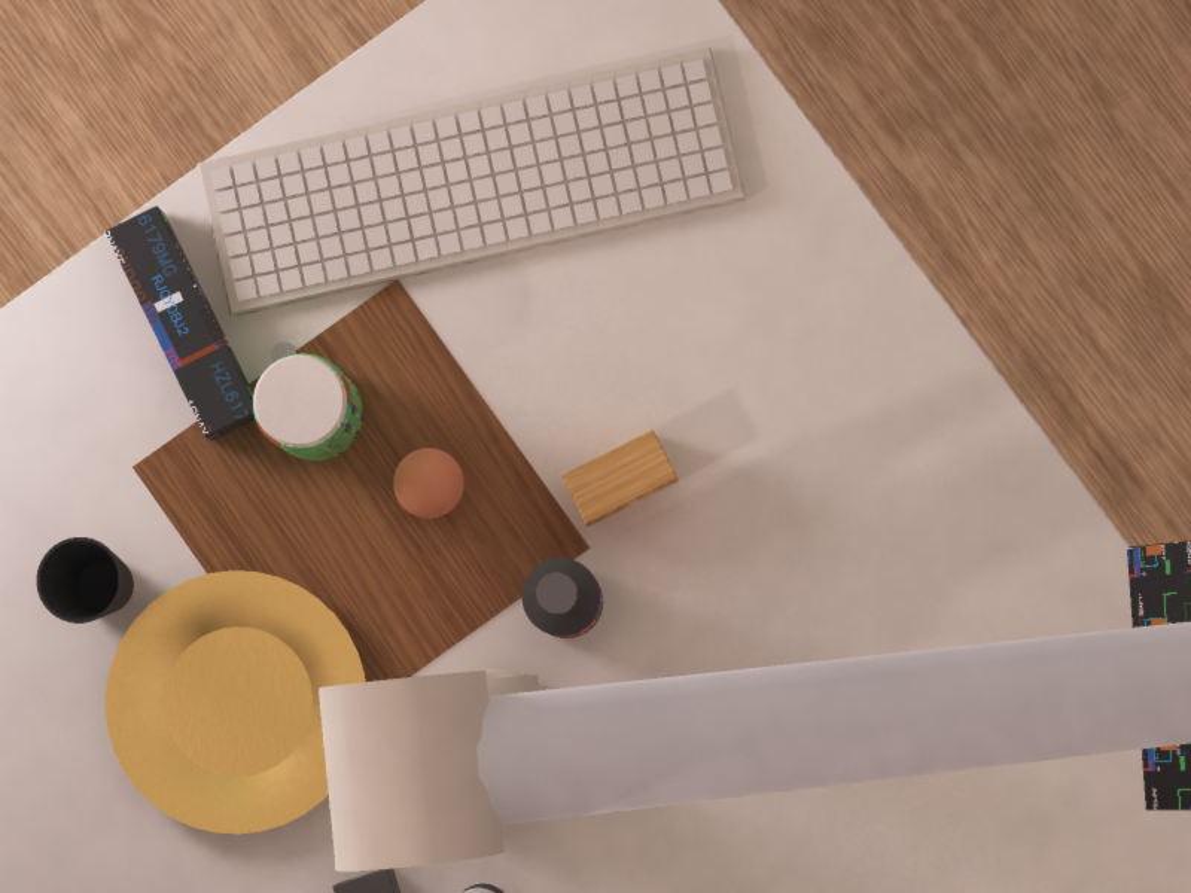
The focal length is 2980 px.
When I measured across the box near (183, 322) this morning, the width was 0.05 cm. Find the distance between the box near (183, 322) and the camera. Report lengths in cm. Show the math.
0.05 cm can't be right, so I'll go by the picture.
True size ≈ 4.9 cm
Edge pixels: (157, 336), (212, 309)
Apparent size = √((212 - 157)² + (336 - 309)²) = 61 px
Distance = focal length · true size / apparent size = 2980 · 4.9 / 61 = 239.4 cm
